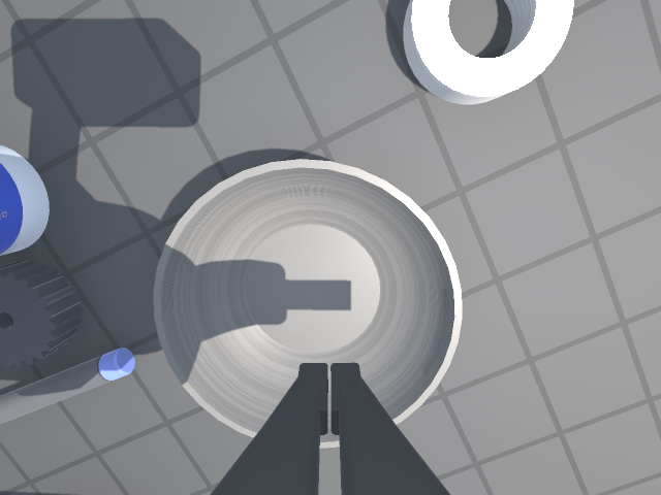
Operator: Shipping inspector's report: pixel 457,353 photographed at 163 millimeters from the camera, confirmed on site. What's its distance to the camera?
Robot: Based on your figure, 163 millimeters.
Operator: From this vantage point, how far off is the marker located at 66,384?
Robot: Depth: 158 millimeters.
